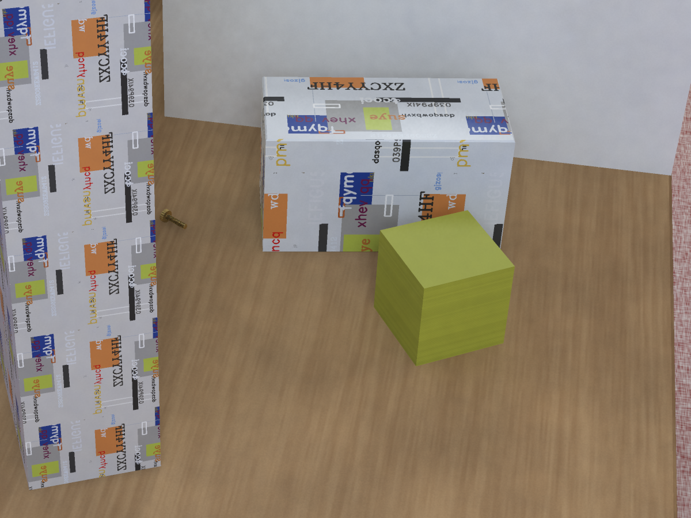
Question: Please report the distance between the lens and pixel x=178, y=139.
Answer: 94.9 cm

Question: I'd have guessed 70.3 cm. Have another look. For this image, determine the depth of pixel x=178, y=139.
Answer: 94.9 cm

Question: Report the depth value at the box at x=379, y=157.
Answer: 83.5 cm

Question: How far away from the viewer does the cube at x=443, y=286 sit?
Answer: 77.6 cm

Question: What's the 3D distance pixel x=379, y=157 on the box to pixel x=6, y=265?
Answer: 24.5 cm

